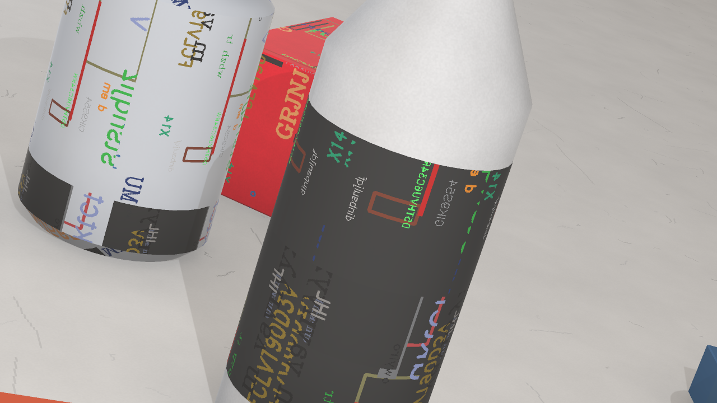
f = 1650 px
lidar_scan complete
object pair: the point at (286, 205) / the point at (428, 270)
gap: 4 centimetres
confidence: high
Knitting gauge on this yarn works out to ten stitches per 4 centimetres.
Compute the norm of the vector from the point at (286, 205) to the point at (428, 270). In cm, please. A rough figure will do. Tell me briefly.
Going straight from the point at (286, 205) to the point at (428, 270) covers 4 centimetres.
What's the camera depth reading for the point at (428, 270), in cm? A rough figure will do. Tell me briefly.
The point at (428, 270) is at a depth of 41 centimetres.
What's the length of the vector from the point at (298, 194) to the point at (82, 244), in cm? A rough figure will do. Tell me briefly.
The Euclidean distance from the point at (298, 194) to the point at (82, 244) measures 13 centimetres.
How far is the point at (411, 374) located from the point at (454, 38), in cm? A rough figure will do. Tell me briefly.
Going straight from the point at (411, 374) to the point at (454, 38) covers 9 centimetres.
